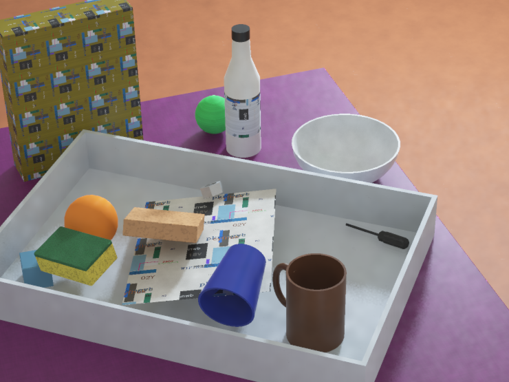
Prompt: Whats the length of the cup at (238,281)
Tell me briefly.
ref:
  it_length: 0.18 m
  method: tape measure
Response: 0.18 m end to end.

